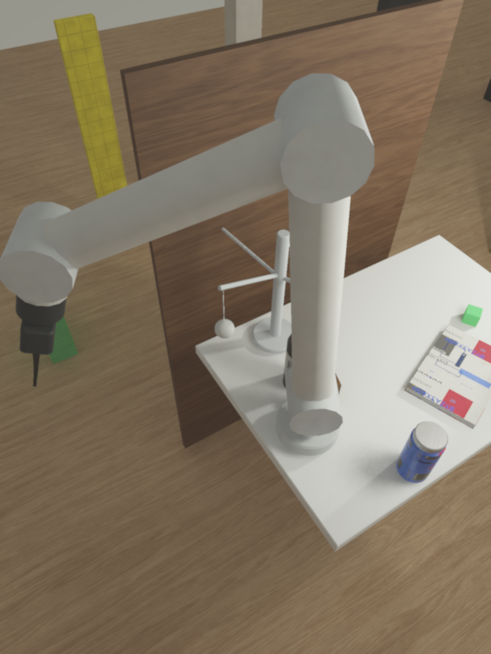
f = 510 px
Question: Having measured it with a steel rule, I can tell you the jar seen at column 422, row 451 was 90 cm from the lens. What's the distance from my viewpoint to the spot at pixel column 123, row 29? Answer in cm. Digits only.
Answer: 454.4

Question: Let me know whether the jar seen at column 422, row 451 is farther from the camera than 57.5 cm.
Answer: yep

